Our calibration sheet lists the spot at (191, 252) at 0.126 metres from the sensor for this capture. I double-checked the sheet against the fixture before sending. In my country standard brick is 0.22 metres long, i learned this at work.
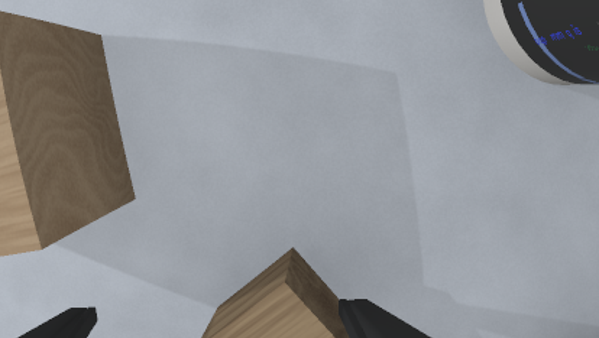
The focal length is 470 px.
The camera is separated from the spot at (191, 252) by 0.126 metres.
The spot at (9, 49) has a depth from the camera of 0.076 metres.
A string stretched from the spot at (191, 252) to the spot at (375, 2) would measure 0.084 metres.
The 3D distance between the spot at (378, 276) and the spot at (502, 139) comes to 0.05 metres.
